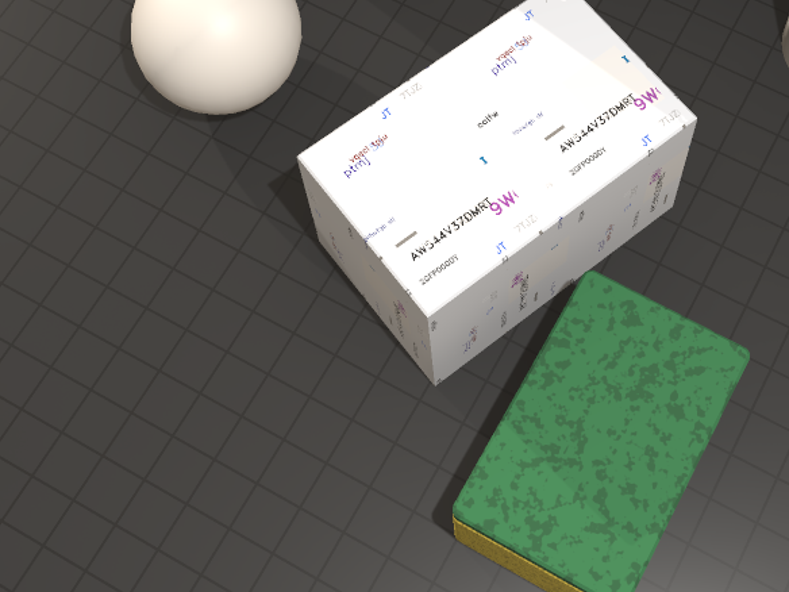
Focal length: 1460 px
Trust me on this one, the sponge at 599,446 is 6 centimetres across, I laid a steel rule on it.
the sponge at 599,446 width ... 6 centimetres
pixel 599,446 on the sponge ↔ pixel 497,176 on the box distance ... 9 centimetres
